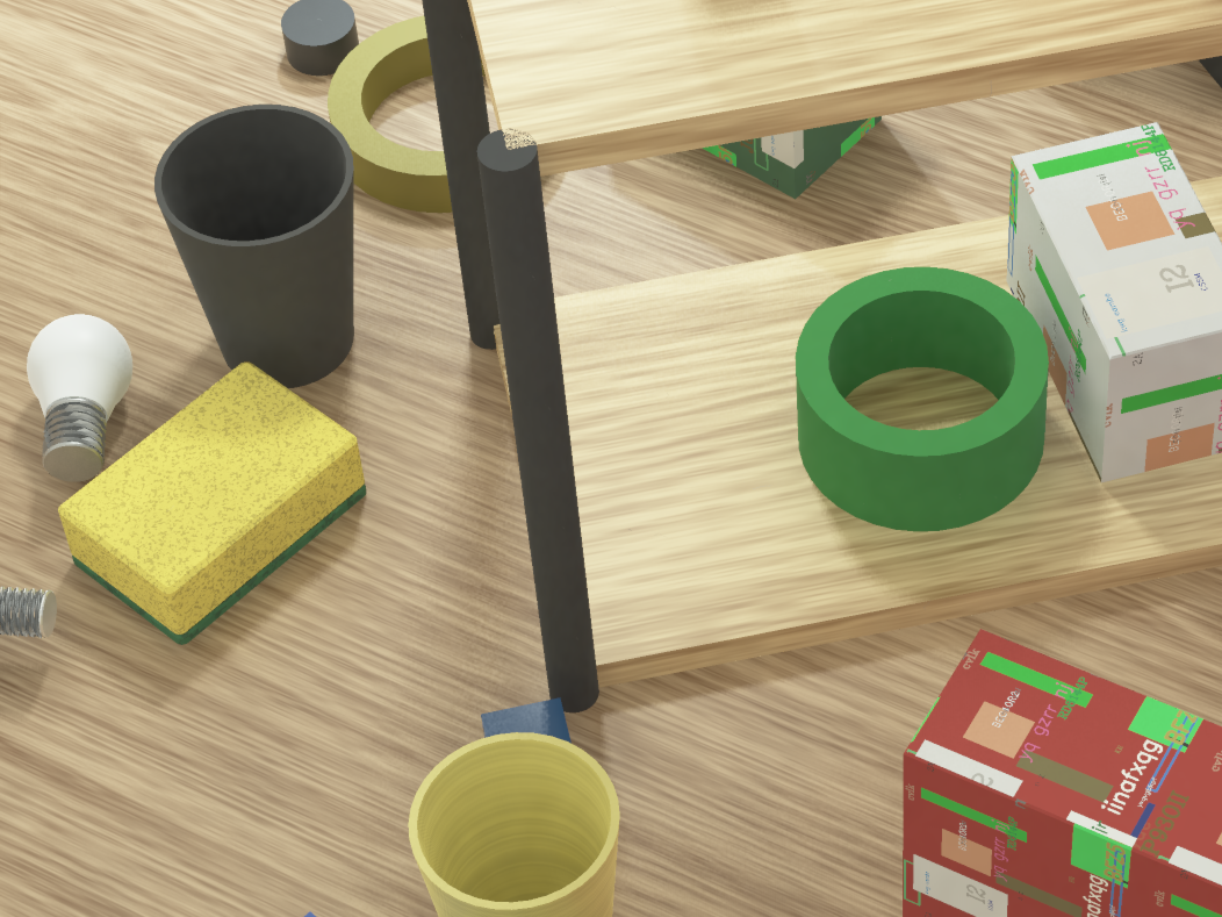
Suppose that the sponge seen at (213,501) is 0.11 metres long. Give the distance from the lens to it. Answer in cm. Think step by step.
Real size = 11.0 cm (from the question)
Edge pixels: (106, 589), (320, 412)
Apparent size = √((320 - 106)² + (589 - 412)²) = 278 px
Focal length ≈ 3370 px
Depth = focal length · real size / apparent size = 3370 · 11.0 / 278 = 133.3 cm
